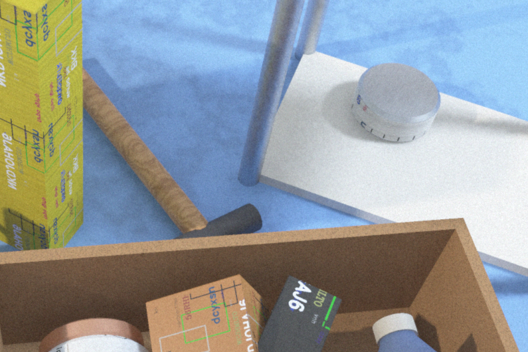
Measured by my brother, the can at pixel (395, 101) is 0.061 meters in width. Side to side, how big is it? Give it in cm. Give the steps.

Actual size = 6.1 cm, as given
No estimate is needed, so the answer is 6.1 cm.
